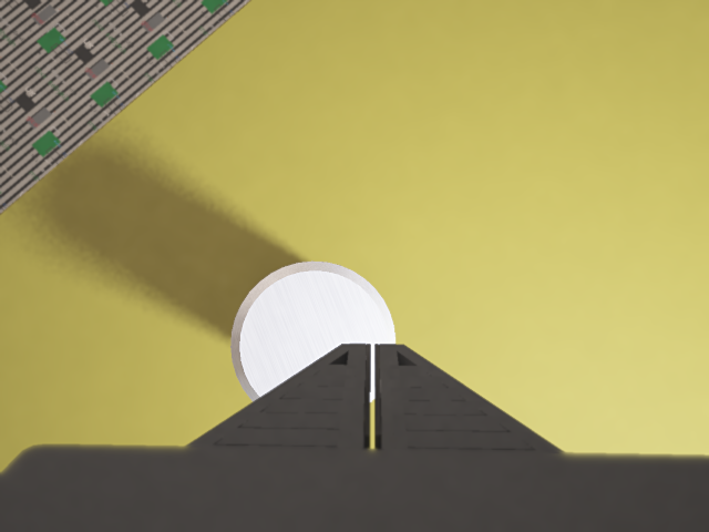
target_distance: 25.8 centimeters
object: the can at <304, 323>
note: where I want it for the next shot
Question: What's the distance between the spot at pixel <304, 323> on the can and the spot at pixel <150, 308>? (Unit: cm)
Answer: 15.5

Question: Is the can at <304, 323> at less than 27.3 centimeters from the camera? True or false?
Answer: true

